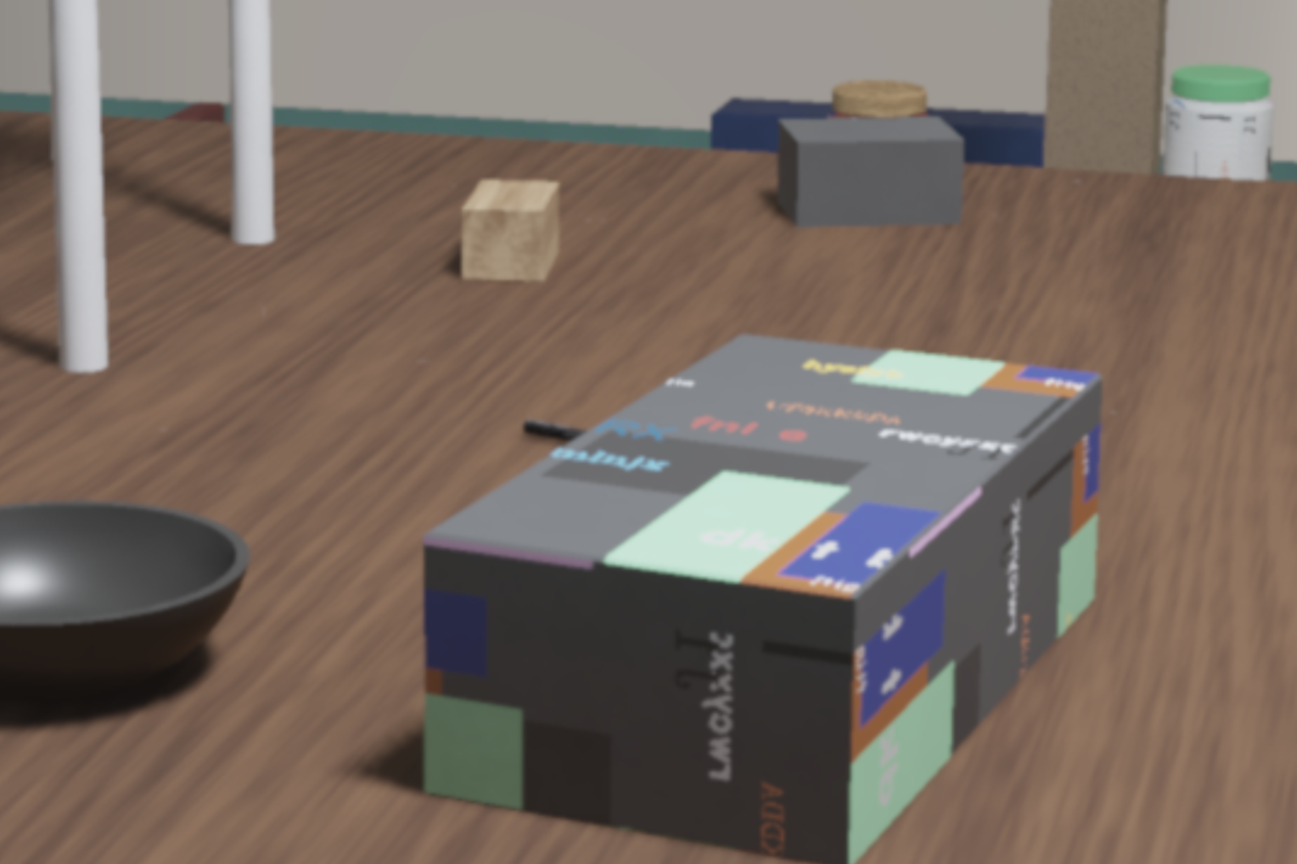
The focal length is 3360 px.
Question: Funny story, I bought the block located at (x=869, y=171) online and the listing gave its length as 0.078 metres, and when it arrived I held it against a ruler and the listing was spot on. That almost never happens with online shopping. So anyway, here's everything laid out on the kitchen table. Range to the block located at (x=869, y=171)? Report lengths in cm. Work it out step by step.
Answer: Physical size ≈ 7.8 cm, as given
Endpoints: (779, 171), (962, 171)
Apparent size = 962 - 779 = 183 px
Distance = focal length * physical size / apparent size = 3360 * 7.8 / 183 = 143.2 cm
